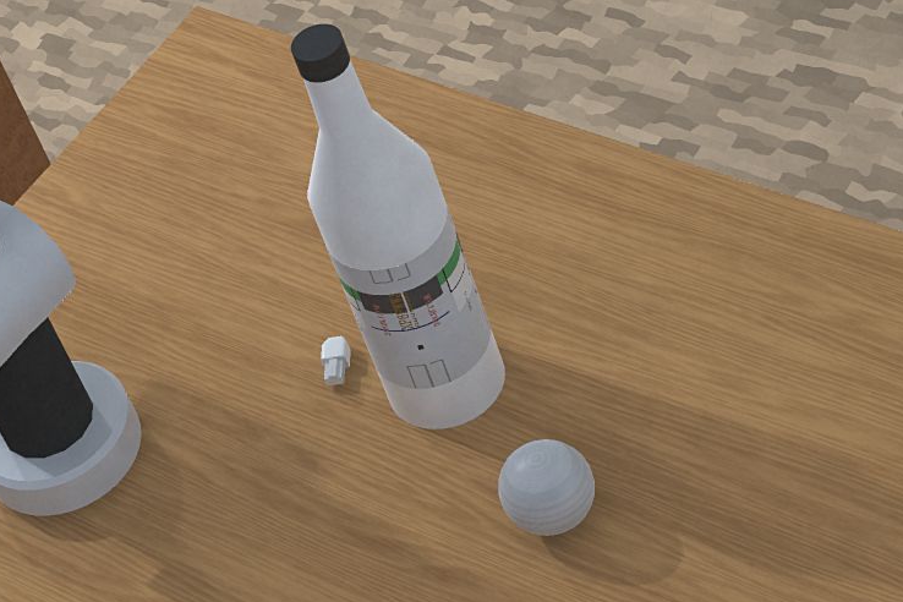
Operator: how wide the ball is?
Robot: Approx. 0.05 m.
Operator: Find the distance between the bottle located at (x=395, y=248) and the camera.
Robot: Approx. 1.69 m.
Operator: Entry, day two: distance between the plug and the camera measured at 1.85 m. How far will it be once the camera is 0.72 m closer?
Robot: 1.13 m.
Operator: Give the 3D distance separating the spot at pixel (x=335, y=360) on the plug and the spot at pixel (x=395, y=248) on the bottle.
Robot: Approx. 0.18 m.
